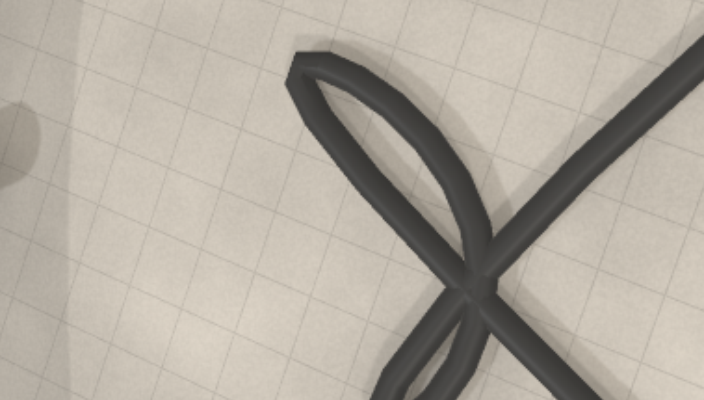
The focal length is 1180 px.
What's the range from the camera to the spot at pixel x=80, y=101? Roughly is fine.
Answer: 27 centimeters
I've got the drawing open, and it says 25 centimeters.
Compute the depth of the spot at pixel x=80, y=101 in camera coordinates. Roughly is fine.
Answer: 25 centimeters
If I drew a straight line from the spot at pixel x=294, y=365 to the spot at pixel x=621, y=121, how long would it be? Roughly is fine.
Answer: 8 centimeters
